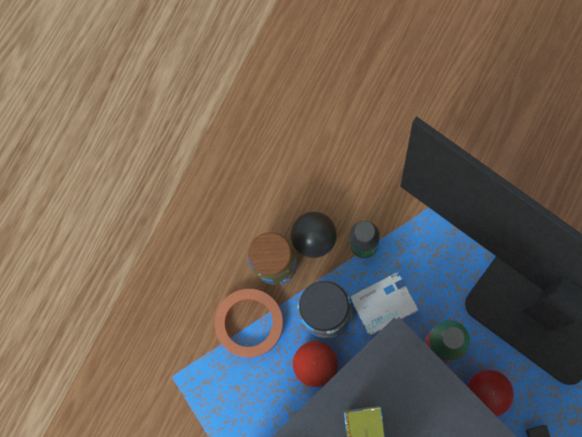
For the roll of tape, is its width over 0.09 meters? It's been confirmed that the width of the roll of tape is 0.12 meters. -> yes
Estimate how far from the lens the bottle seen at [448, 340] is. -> That's 1.52 meters.
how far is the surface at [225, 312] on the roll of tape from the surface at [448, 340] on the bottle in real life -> It comes to 0.42 meters.
